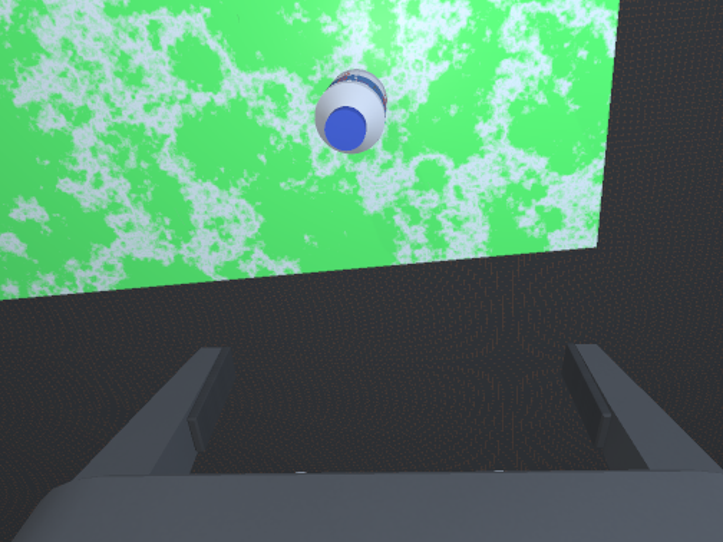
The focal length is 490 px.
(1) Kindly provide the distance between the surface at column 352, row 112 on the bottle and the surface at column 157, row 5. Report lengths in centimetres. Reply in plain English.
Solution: My estimate is 22.3 cm.
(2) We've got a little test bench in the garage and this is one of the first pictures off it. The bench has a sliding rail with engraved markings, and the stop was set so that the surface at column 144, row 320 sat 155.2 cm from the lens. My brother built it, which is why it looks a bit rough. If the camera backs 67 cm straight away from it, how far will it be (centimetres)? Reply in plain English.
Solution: It works out to 222.2 cm.
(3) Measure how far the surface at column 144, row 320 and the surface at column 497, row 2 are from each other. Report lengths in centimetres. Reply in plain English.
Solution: 143.4 cm
